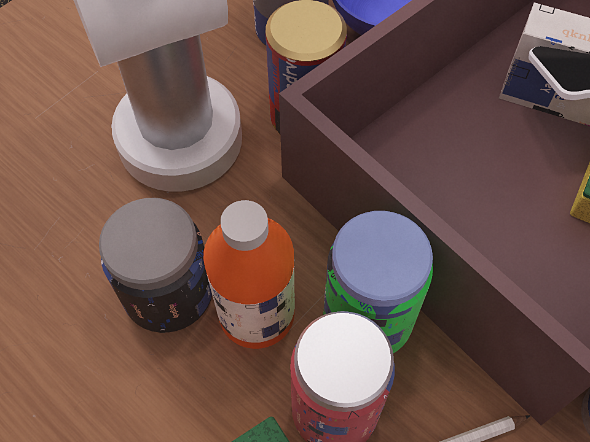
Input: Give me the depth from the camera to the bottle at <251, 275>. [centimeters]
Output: 48.1 cm.
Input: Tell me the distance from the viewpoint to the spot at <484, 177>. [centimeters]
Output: 65.9 cm.
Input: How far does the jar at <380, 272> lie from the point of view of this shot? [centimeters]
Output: 48.4 cm.
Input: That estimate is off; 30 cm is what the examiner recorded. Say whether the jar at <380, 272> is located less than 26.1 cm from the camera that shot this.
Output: No.
